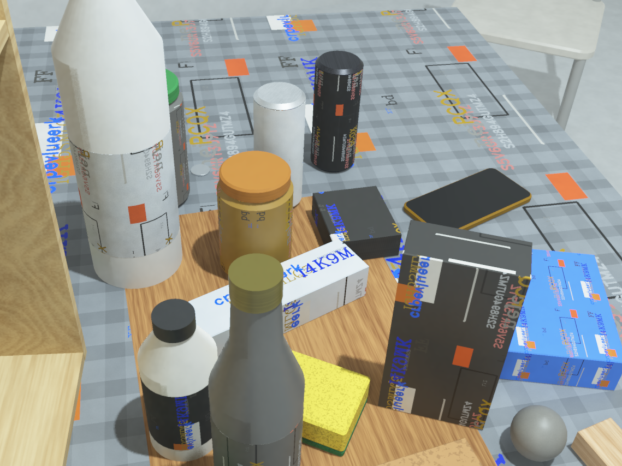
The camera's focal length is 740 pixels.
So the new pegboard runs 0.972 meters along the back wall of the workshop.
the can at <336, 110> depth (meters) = 0.818
